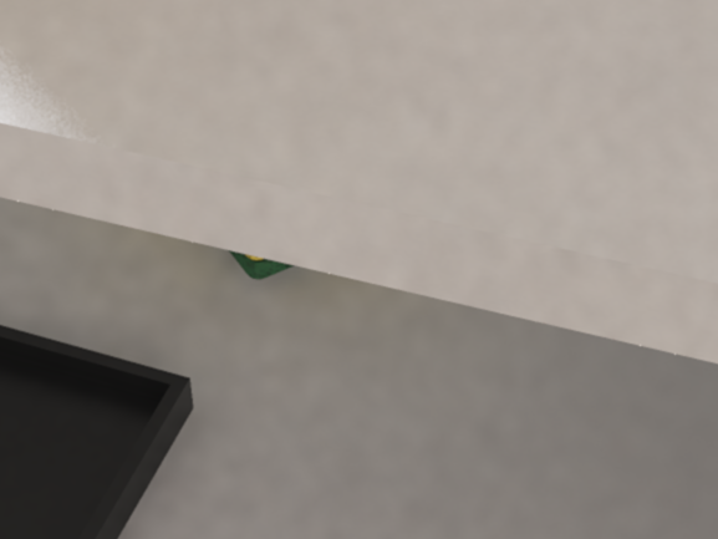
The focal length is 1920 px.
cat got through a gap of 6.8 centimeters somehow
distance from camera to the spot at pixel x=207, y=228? 21.5 centimeters
